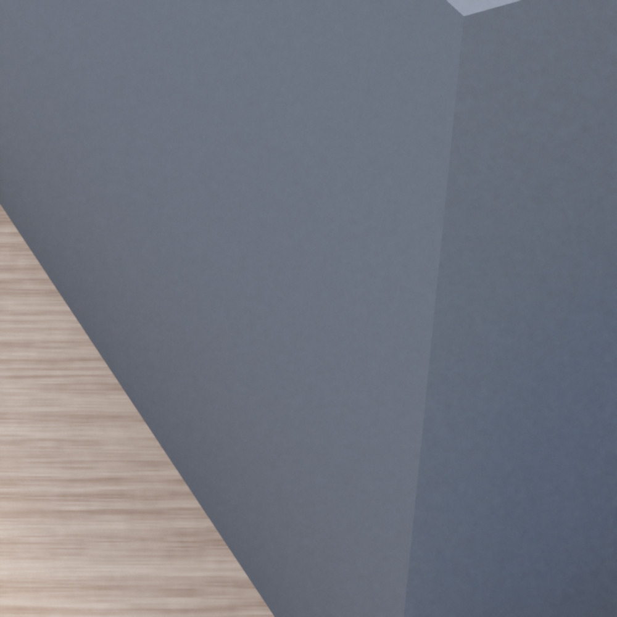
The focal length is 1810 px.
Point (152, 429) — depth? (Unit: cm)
About 53 centimeters.
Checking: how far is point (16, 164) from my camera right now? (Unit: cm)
About 57.6 centimeters.
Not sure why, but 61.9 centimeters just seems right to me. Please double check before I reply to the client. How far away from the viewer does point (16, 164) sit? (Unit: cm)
About 57.6 centimeters.
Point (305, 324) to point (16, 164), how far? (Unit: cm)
About 20.5 centimeters.
